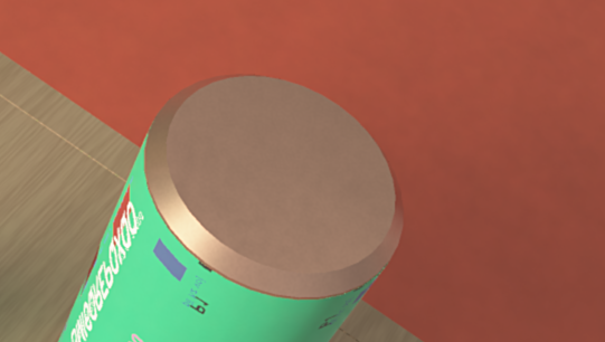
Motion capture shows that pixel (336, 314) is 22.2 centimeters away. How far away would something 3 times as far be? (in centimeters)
That would be 66.6 centimeters.

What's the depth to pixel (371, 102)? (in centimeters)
Depth: 64.3 centimeters.

